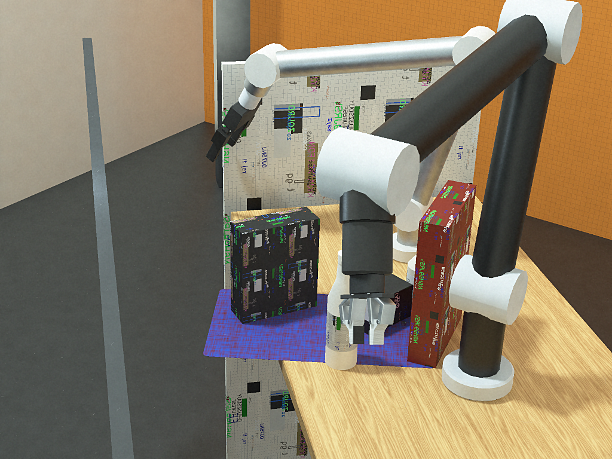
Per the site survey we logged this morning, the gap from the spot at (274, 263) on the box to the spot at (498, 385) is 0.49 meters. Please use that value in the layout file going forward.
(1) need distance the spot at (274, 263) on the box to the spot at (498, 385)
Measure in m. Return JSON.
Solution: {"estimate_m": 0.49}
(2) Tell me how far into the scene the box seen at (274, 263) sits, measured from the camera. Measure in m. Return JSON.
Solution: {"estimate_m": 1.94}
